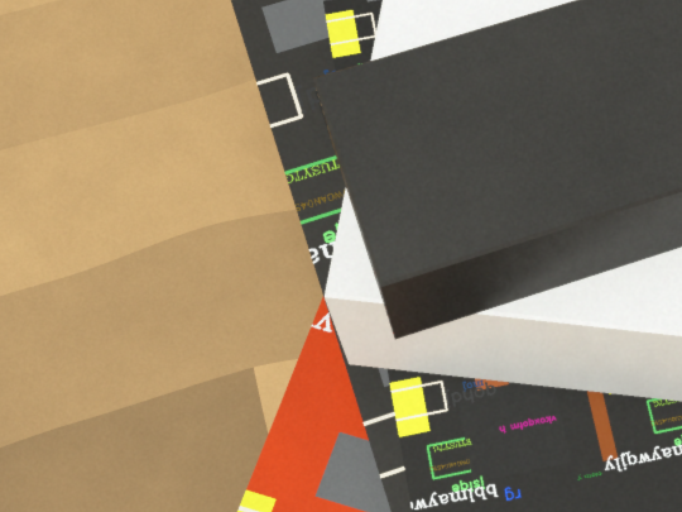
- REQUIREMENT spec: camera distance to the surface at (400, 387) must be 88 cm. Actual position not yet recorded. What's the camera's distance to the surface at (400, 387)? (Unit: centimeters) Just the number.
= 42.2
